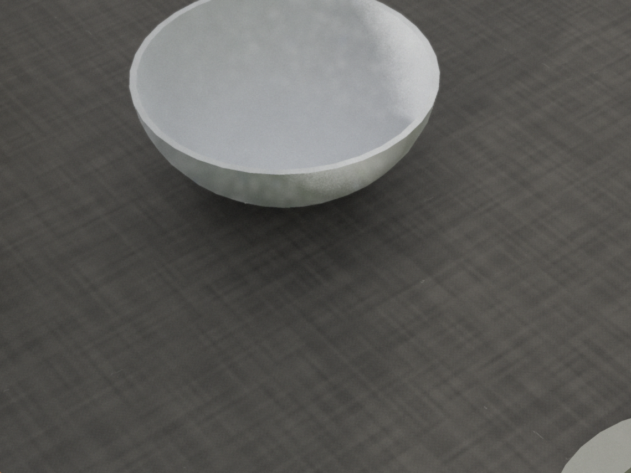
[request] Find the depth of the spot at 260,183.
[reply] 582 millimetres
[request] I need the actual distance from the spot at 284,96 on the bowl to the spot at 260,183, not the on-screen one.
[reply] 108 millimetres
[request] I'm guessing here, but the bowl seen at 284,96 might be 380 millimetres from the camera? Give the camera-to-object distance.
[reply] 680 millimetres
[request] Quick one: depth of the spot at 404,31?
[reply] 651 millimetres
